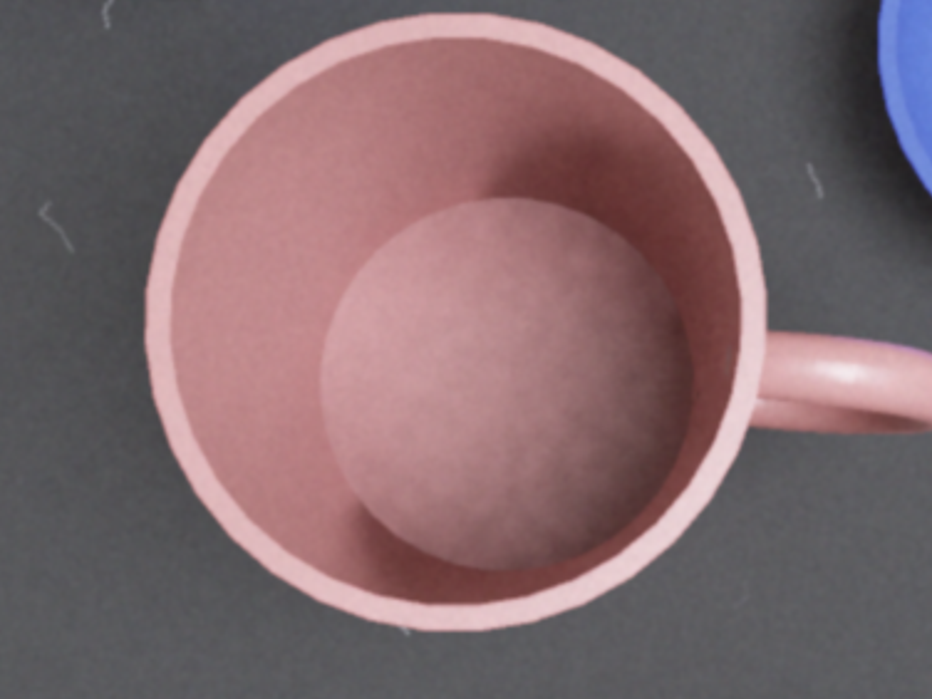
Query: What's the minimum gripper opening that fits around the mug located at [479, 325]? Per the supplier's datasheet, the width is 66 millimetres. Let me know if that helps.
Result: 66 millimetres
